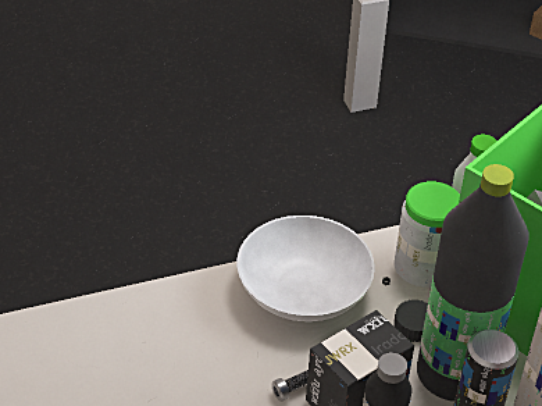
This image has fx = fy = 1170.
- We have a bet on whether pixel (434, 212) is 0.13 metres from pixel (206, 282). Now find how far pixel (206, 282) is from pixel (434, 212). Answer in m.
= 0.3
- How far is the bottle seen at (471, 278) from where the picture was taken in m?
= 1.21
